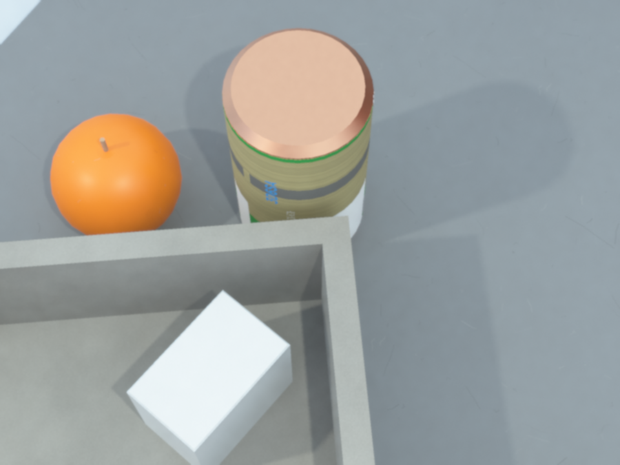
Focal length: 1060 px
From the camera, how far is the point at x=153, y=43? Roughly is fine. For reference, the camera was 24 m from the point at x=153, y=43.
Roughly 24 in. The 24 m figure must have the wrong number or unit.
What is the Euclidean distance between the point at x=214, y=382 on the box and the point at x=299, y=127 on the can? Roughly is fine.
Around 5 in, point to point.
